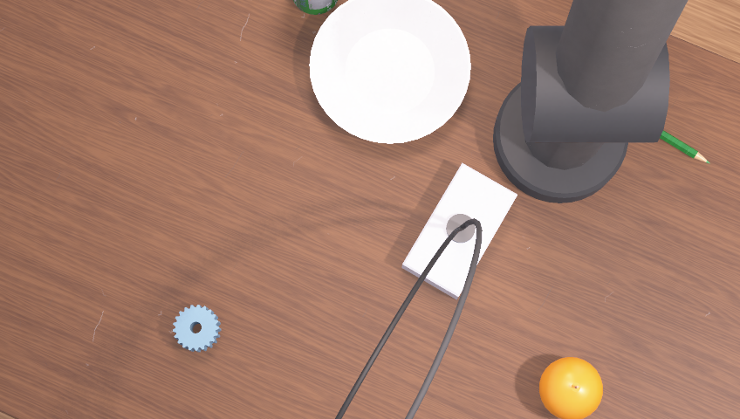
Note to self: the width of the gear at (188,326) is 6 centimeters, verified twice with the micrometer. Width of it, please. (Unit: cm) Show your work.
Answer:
Actual size ≈ 6.0 cm (as stated)
There's nothing to calculate: the width is 6.0 cm.
